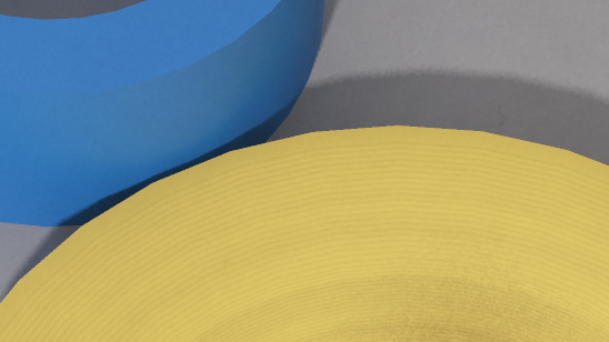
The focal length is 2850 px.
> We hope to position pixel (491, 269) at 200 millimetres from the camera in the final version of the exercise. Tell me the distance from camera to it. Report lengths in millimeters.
541 millimetres.
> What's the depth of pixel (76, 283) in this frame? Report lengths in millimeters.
529 millimetres.
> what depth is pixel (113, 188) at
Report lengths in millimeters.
543 millimetres.
